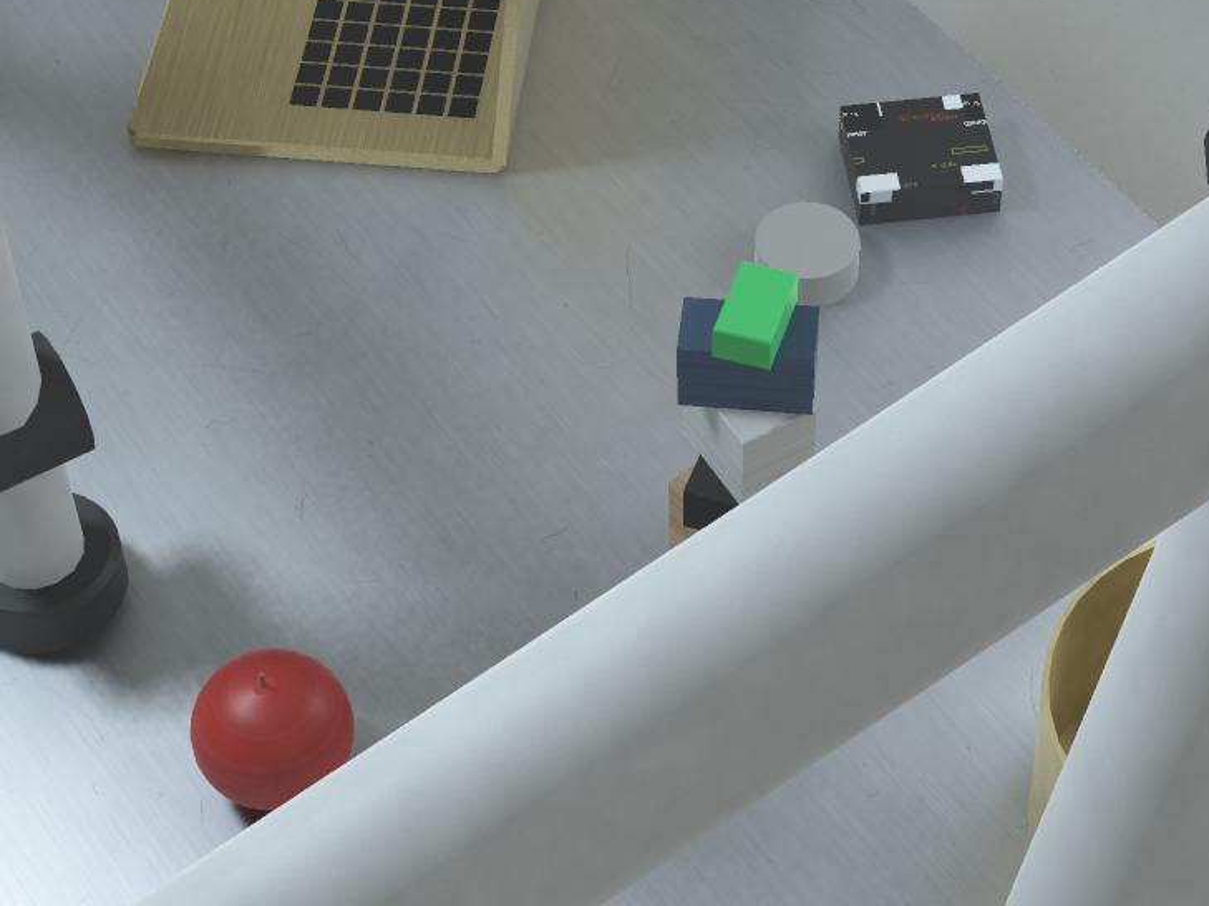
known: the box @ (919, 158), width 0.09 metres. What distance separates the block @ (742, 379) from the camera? About 1.49 metres
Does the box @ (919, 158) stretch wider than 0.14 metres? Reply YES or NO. NO
